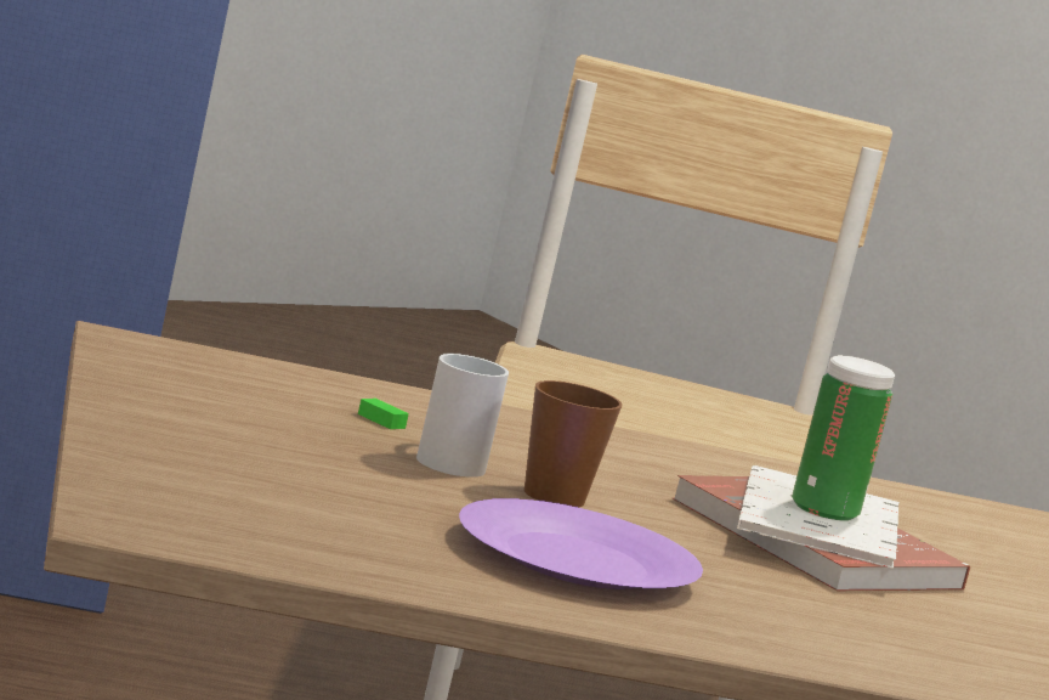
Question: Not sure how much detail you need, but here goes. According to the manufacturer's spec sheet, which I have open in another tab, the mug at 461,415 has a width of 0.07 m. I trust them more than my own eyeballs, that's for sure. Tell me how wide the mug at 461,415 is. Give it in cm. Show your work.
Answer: Actual span ≈ 7.0 cm (as stated)
Answer: 7.0 cm
